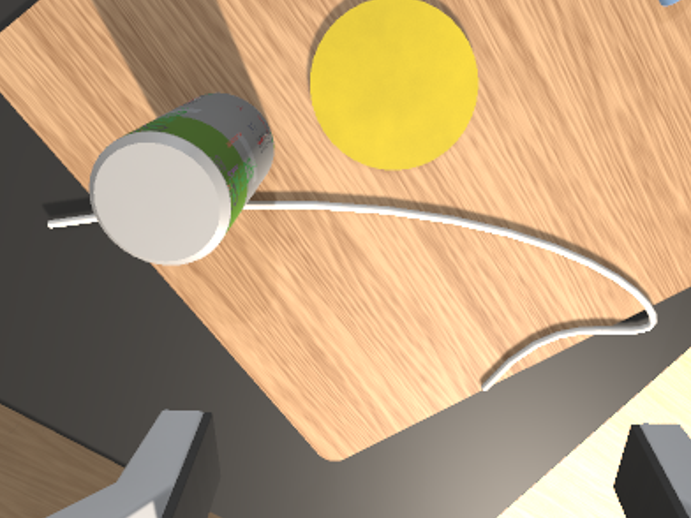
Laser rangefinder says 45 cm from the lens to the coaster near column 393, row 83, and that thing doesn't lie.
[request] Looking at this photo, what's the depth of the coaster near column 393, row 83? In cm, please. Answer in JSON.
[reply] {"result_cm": 45}
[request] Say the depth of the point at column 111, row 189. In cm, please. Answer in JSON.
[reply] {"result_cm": 34.4}
